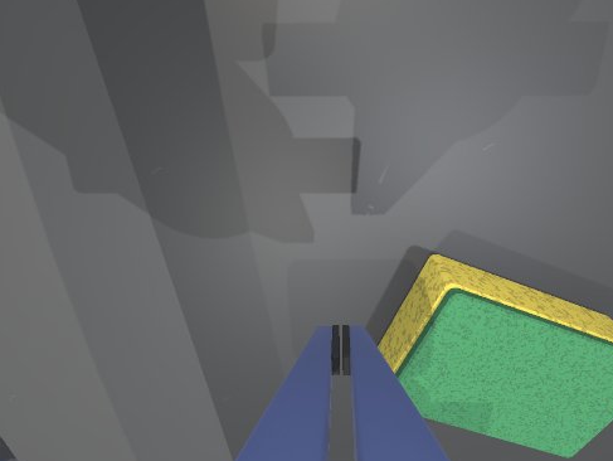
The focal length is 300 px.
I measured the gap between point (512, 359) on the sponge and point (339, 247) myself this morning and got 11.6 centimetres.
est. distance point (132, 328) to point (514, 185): 27.4 centimetres
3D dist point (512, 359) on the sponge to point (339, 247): 11.6 centimetres
